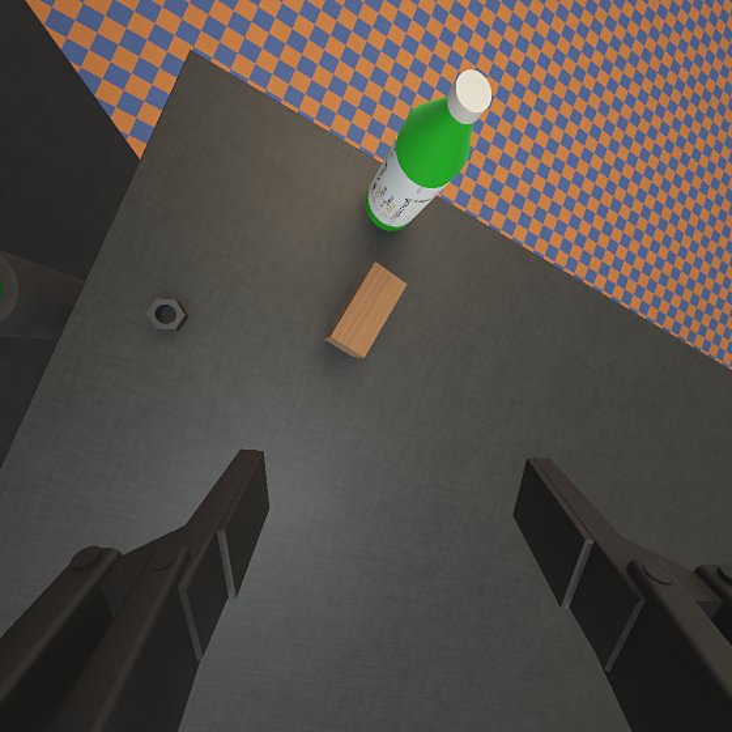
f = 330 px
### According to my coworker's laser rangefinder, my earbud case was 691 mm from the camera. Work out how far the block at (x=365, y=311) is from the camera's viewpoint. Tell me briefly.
Roughly 365 mm.

